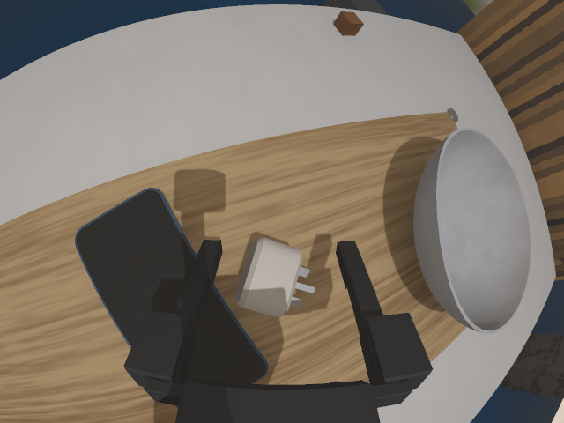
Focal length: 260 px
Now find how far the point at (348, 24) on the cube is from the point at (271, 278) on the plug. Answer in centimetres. 29.1cm.
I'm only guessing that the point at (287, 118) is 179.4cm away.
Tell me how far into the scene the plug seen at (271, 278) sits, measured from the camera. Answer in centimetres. 15.1cm.
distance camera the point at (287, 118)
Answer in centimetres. 21.8cm.
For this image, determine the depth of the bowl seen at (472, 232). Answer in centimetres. 25.4cm.
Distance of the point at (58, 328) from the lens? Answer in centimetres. 12.9cm.
